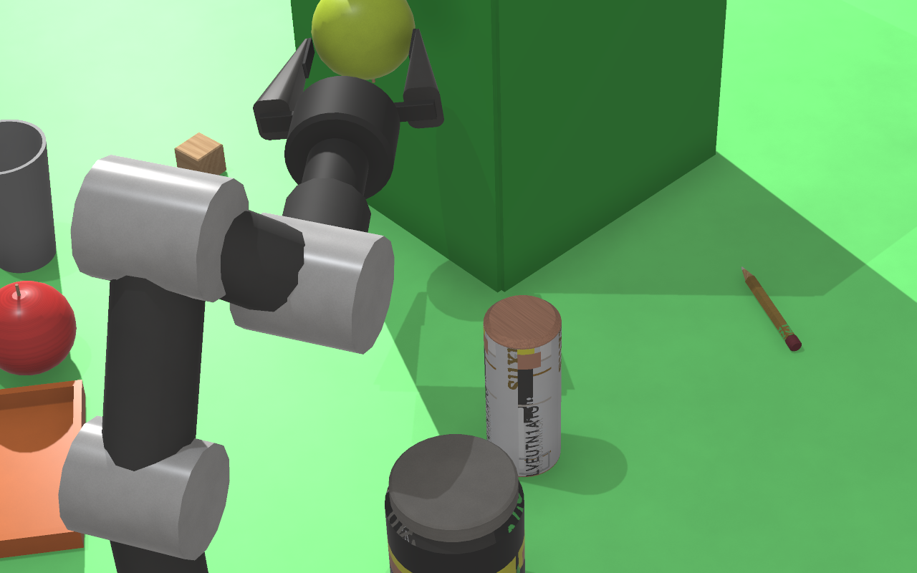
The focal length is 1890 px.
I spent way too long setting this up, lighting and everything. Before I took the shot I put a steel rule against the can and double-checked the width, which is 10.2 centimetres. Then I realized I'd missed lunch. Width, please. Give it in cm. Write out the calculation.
Actual size = 10.2 cm (as stated)
Answer: 10.2 cm
